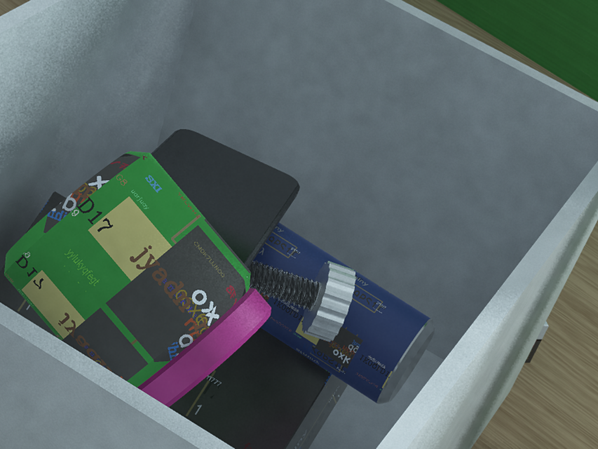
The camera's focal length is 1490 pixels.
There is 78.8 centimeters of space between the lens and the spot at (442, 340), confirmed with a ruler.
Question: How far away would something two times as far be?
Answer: That comes to 157.6 centimeters.

